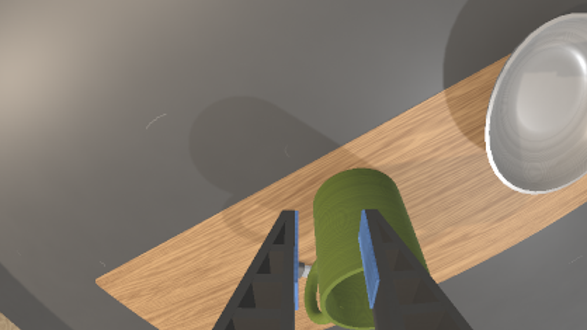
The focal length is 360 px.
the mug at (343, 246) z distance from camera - 20.8 cm
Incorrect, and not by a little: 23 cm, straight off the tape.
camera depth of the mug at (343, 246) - 23 cm
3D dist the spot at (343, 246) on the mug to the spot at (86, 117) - 22.7 cm
